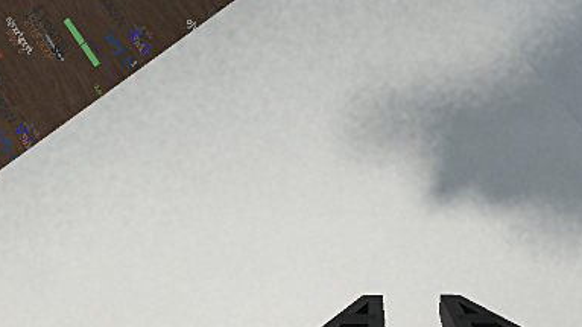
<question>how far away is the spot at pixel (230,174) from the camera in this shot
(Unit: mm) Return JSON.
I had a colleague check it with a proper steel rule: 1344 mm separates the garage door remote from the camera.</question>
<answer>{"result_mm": 164}</answer>
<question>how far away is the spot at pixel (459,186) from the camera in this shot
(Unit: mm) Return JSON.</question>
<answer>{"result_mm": 134}</answer>
